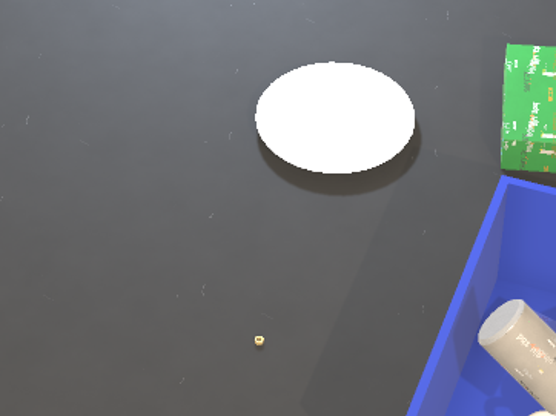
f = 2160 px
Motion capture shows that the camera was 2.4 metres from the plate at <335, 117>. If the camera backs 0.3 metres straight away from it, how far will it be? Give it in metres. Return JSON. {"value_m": 2.7}
